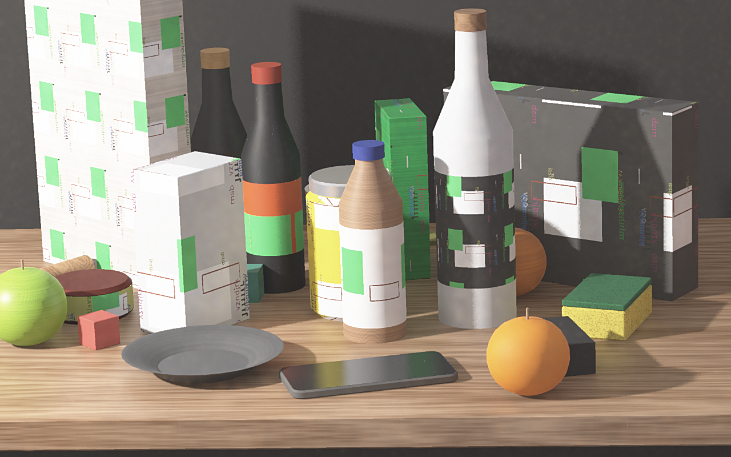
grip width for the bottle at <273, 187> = 0.06 m
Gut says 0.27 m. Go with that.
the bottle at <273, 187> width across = 0.06 m
